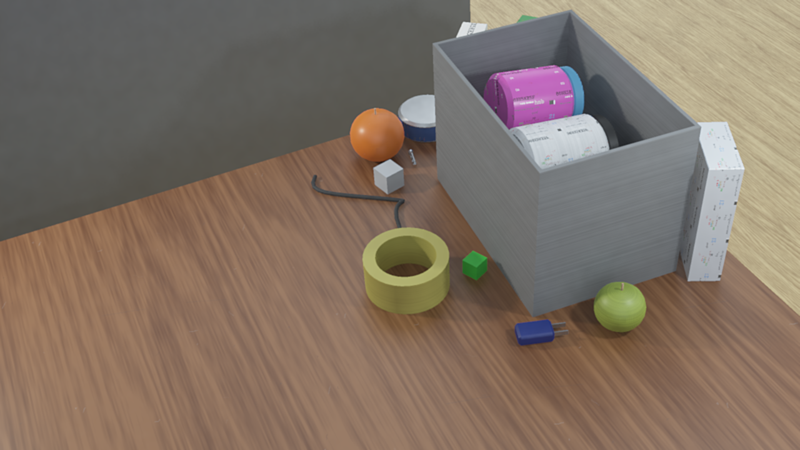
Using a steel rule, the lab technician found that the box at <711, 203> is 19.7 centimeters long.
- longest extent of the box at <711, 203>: 19.7 centimeters
